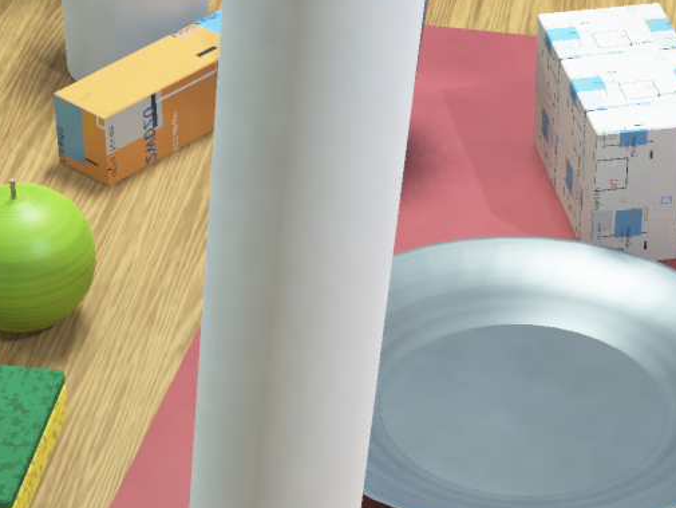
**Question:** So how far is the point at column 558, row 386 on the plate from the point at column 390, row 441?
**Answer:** Somewhere around 8.9 centimeters.

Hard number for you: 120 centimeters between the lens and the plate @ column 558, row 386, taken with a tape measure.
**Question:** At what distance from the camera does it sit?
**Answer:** You said it's 120 centimeters.

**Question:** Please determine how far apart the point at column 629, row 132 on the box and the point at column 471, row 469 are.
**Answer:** It comes to 20.5 centimeters.

